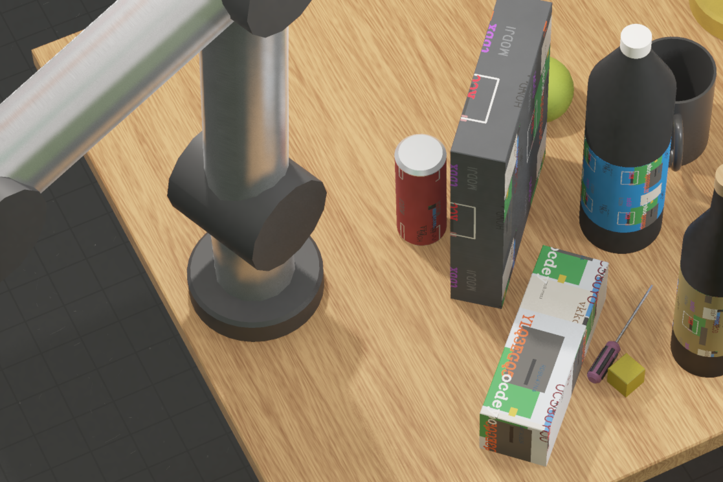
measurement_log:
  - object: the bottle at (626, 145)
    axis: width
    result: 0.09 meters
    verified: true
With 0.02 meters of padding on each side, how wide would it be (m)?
0.13 meters
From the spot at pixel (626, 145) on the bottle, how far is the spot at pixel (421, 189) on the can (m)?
0.23 meters
